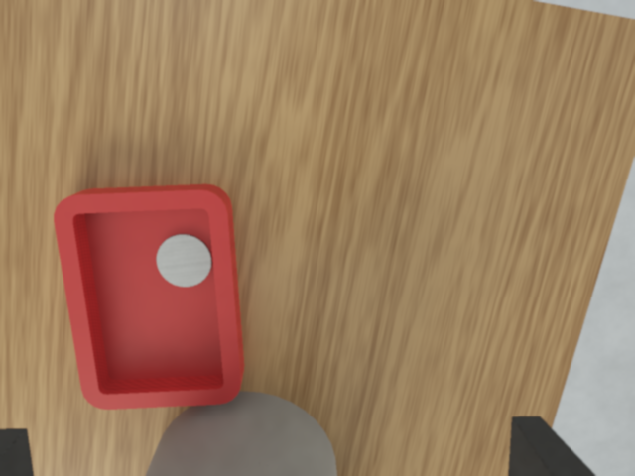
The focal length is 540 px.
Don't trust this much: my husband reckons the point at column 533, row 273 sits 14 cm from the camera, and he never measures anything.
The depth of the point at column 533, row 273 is 24.4 cm.
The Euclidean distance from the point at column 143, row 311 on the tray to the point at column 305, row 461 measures 9.5 cm.
